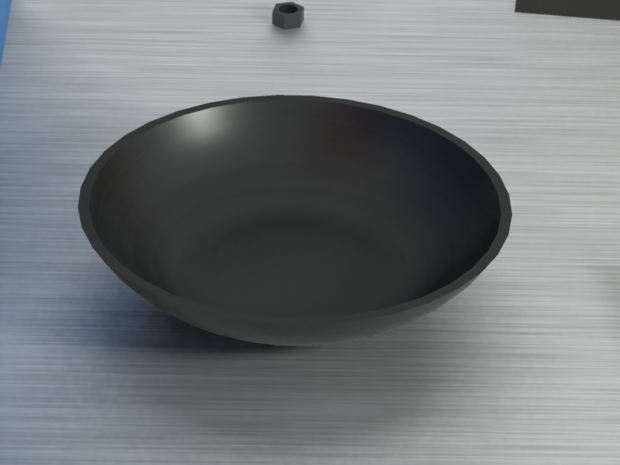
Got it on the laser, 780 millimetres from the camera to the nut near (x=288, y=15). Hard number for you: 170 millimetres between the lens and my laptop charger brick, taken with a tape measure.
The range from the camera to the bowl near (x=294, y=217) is 677 millimetres.
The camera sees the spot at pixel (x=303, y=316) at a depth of 635 millimetres.
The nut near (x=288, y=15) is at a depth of 780 millimetres.
